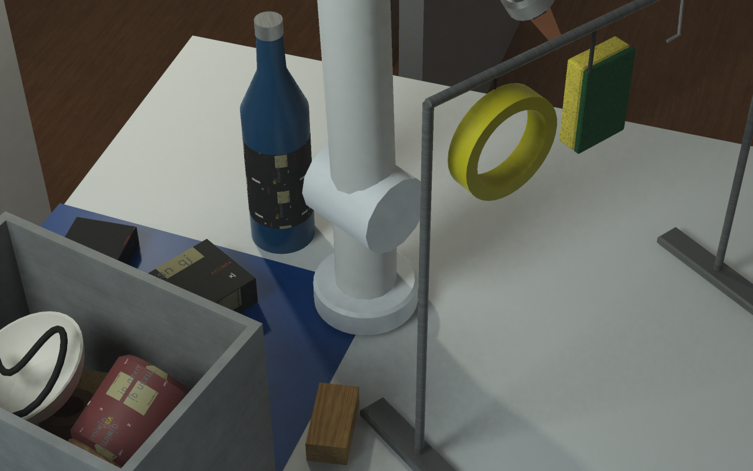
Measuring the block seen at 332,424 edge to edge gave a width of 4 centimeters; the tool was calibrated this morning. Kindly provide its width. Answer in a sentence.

The span of the block seen at 332,424 from edge to edge is 4 centimeters.

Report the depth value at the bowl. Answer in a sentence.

The camera sees the bowl at a depth of 117 centimeters.

